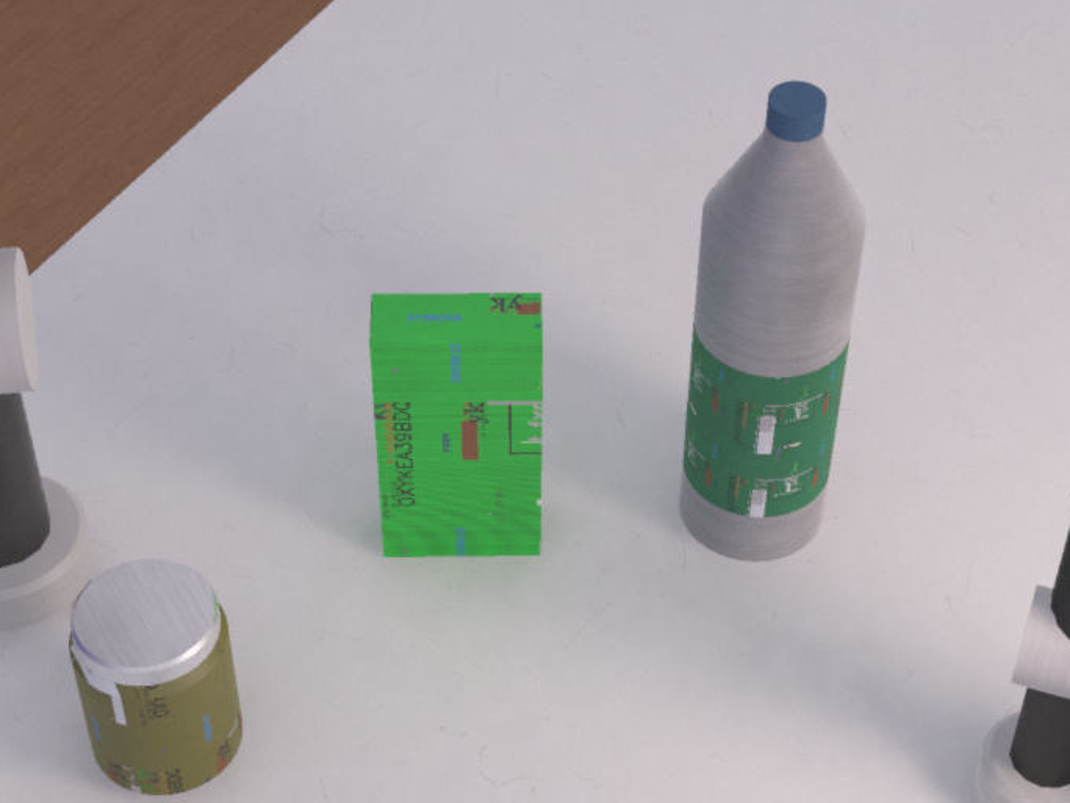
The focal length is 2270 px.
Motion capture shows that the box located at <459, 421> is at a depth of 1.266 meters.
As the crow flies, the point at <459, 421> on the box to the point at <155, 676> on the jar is 0.228 meters.
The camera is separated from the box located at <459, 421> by 1.266 meters.
